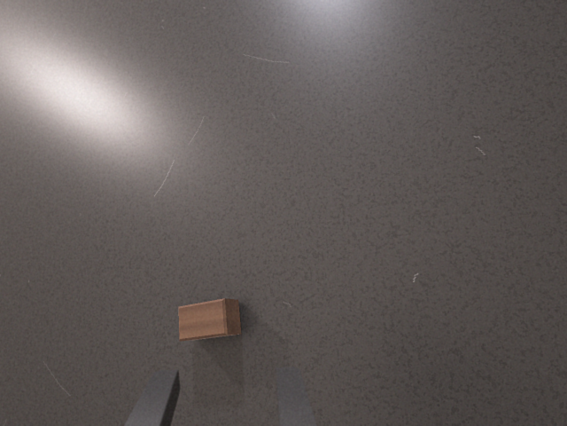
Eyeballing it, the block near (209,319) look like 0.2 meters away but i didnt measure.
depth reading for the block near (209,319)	0.214 meters
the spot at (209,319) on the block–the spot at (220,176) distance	0.107 meters
